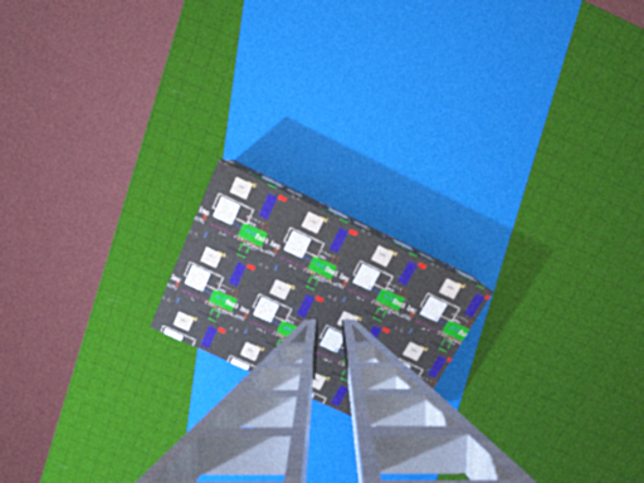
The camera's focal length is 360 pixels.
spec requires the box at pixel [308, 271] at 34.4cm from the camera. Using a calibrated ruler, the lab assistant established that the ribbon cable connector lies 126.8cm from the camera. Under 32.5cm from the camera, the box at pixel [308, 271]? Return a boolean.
true
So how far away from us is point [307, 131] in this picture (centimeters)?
29.2
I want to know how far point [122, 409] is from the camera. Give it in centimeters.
34.8
